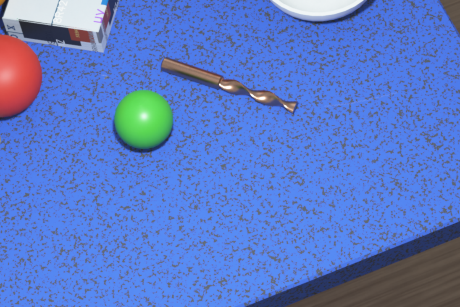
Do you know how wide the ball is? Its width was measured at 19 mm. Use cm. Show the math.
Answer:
Actual size = 1.9 cm, as given
So the width is 1.9 cm.
